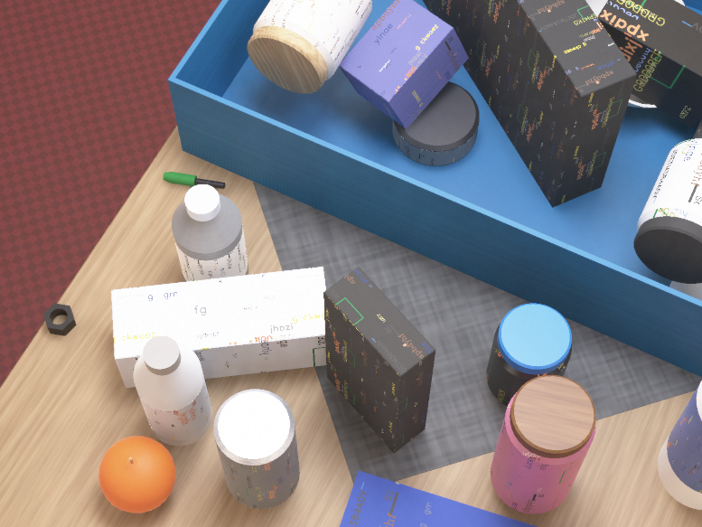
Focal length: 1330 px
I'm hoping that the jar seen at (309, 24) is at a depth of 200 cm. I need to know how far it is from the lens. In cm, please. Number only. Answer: 122.6
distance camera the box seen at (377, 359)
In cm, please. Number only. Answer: 105.6
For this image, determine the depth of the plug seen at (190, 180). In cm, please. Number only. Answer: 131.1
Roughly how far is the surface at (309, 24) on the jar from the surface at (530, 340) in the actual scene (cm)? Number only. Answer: 35.4
